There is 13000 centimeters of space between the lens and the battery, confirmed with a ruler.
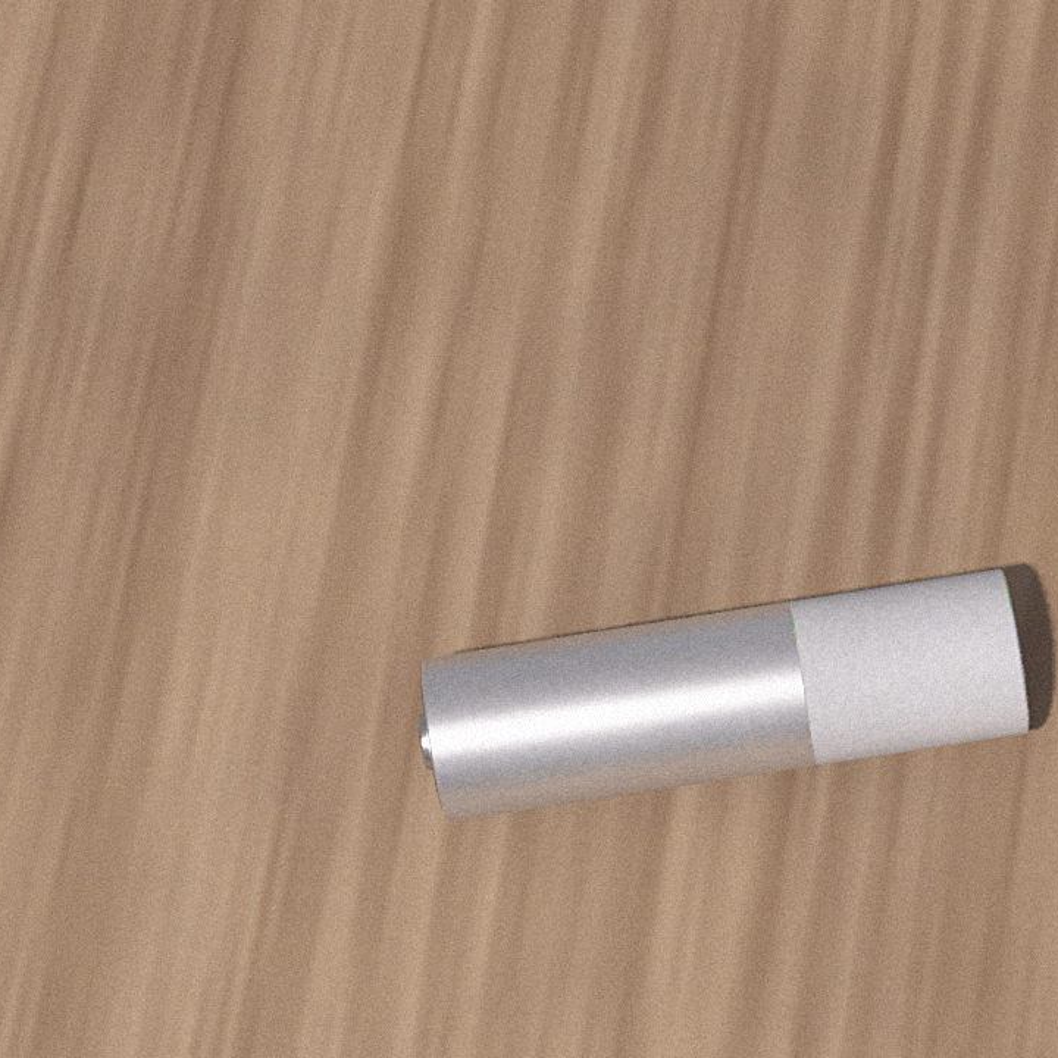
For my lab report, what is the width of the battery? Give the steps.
13000 centimeters can't be right, so I'll go by the picture.
Depth ~ 47.6 cm
Opposite edges: (707, 615), (733, 778)
Span in pixels = sqrt((733 - 707)**2 + (778 - 615)**2) = 165 px
Focal length ~ 4360 px
Real span = depth * span in pixels / focal length = 47.6 * 165 / 4360 = 1.8 cm
